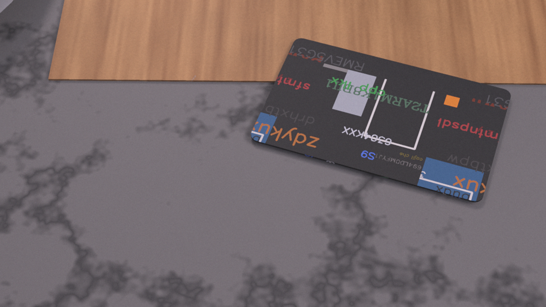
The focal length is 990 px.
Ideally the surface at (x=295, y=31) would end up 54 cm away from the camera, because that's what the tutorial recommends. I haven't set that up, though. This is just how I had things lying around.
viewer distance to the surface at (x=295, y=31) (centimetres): 39
